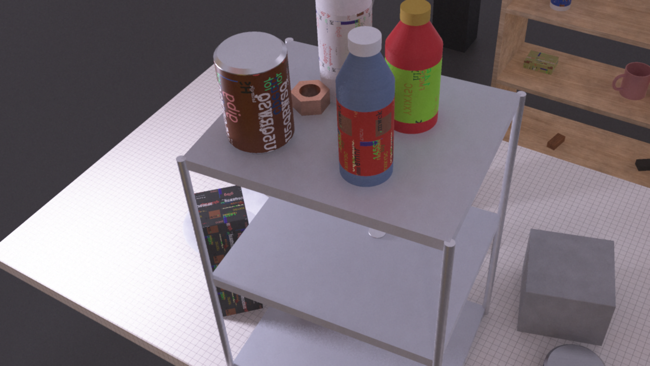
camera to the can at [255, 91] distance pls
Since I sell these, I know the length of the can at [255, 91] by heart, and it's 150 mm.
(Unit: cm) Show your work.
Physical span ≈ 15.0 cm (from the question)
Opposite edges: (246, 32), (266, 153)
Apparent span = sqrt((266 - 246)^2 + (153 - 32)^2) = 123 px
Focal length ≈ 750 px
Distance = focal length * physical span / apparent span = 750 * 15.0 / 123 = 91.5 cm
